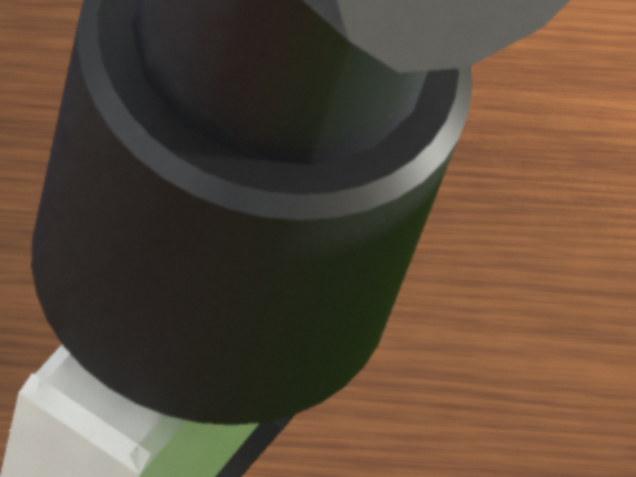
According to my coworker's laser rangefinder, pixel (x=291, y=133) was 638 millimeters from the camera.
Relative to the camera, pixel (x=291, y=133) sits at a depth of 638 millimeters.
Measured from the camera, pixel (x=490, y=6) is 587 millimeters away.
